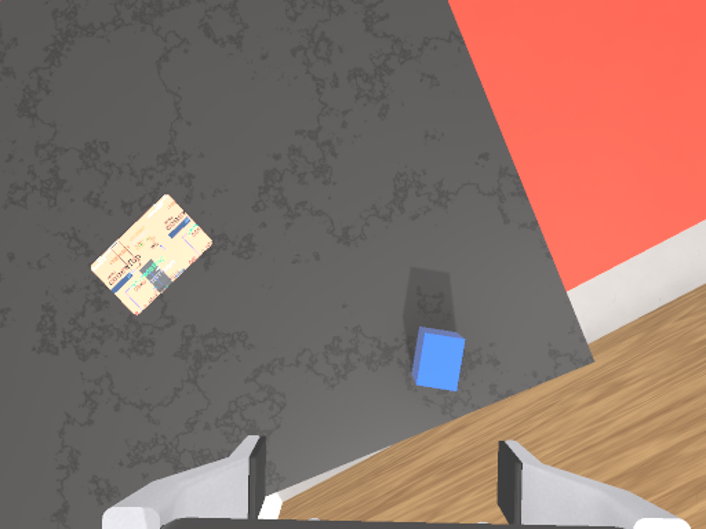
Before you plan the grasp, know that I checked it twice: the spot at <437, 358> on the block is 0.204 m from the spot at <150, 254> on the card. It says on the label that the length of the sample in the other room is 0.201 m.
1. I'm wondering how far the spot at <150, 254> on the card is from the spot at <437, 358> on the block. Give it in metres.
Straight line: 0.204 m.
